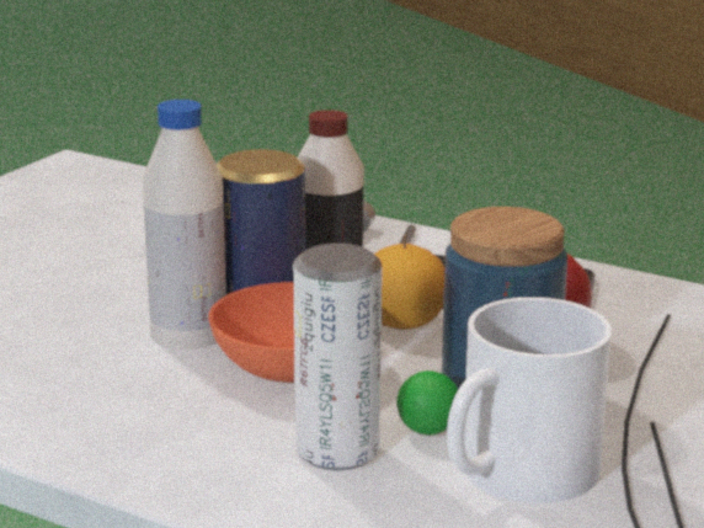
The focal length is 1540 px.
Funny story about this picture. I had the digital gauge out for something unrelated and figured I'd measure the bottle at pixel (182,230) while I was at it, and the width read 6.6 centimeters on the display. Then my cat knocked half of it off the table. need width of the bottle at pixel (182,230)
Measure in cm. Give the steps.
Real span ~ 6.6 cm (your figure)
No estimate is needed, so the answer is 6.6 cm.
